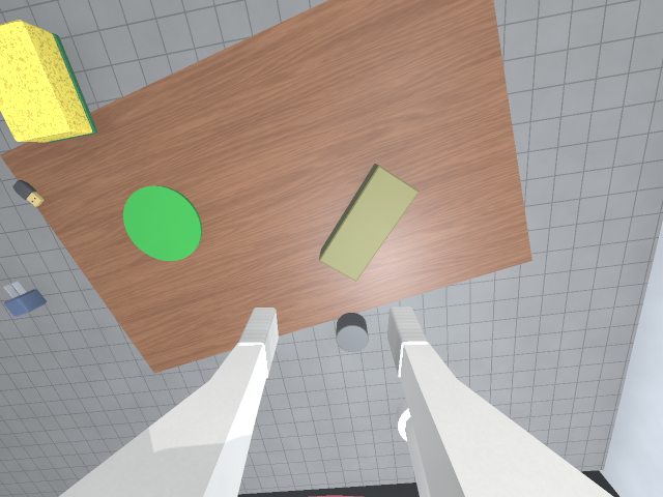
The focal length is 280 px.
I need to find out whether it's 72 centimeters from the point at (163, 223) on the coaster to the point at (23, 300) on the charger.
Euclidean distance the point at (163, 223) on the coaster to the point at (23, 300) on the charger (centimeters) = 21
